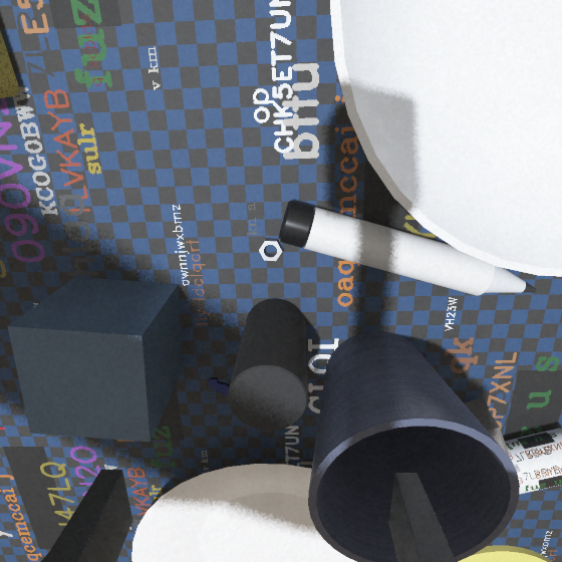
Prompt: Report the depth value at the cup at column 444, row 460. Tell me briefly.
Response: Close to 0.186 meters.

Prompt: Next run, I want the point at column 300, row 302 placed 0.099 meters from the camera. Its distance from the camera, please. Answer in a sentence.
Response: It's 0.208 meters away.

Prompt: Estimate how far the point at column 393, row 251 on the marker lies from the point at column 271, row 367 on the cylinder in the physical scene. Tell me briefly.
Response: Estimated: 0.072 meters.

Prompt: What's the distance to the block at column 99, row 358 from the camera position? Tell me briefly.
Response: Approximately 0.163 meters.

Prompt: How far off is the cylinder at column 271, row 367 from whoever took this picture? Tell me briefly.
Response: Roughly 0.152 meters from the viewpoint.

